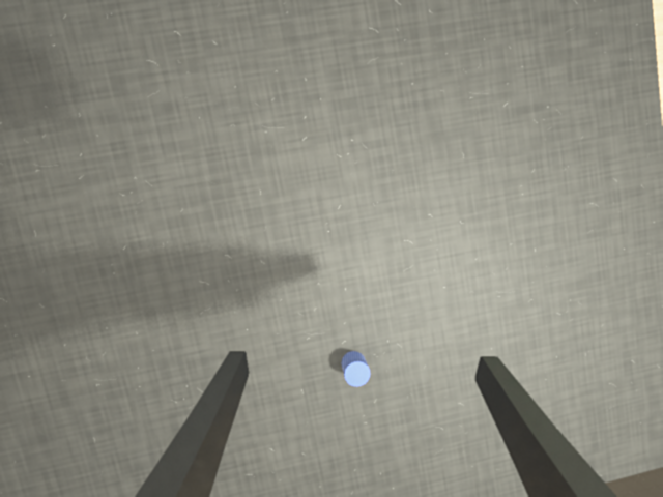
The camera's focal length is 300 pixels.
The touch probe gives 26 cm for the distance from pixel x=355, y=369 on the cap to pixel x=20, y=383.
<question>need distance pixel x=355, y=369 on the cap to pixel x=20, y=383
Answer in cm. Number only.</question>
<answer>26</answer>
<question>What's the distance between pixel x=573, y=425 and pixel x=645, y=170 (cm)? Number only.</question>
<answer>24</answer>
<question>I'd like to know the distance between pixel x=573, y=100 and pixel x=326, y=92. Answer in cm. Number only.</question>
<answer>21</answer>
